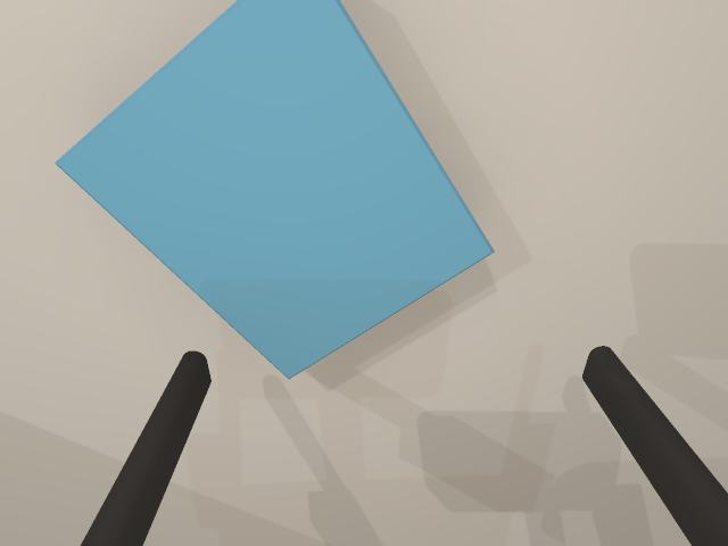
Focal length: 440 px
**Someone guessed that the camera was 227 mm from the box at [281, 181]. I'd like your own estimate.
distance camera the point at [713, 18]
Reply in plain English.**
I'd estimate 109 mm.

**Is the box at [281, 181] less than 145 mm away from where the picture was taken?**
Yes.

